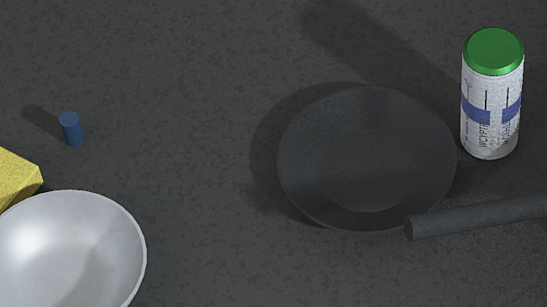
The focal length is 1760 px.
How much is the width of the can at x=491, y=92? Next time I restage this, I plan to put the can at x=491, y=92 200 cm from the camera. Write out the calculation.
Depth ≈ 153.3 cm
Edge pixels: (462, 92), (520, 94)
Size in pixels = √((520 − 462)² + (94 − 92)²) = 58 px
Real size = depth × size in pixels / focal length = 153.3 × 58 / 1760 = 5.1 cm
